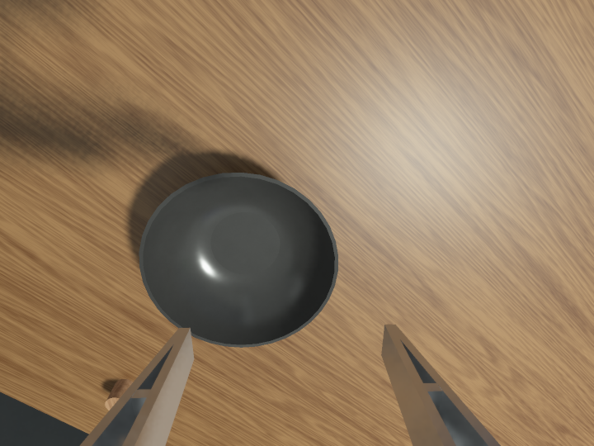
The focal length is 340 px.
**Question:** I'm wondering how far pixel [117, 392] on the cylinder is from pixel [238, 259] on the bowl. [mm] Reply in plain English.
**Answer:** The direct distance between pixel [238, 259] on the bowl and pixel [117, 392] on the cylinder works out to 198 millimetres.

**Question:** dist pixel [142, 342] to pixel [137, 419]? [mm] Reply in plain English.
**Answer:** The vector from pixel [142, 342] to pixel [137, 419] has a length of 310 millimetres.

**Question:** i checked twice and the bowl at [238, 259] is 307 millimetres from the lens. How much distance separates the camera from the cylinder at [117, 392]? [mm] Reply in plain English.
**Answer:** The z-distance from the camera to the cylinder at [117, 392] is 337 millimetres.

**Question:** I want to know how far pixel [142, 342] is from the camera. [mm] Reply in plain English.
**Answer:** The depth of pixel [142, 342] is 338 millimetres.

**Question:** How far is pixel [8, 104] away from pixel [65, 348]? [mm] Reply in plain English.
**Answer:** Pixel [8, 104] and pixel [65, 348] are 231 millimetres apart.

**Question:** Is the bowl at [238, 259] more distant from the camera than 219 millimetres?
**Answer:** Yes.

